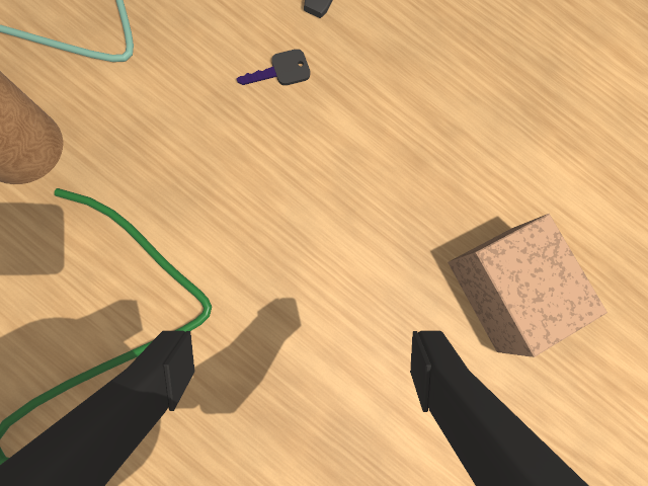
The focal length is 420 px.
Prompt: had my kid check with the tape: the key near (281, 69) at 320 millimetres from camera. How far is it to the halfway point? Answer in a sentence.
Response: That comes to 160 millimetres.

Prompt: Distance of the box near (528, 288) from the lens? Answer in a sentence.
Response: That's 265 millimetres.

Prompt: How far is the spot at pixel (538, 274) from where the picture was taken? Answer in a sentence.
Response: It's 267 millimetres away.

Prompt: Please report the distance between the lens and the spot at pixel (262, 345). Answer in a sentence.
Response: The depth is 285 millimetres.

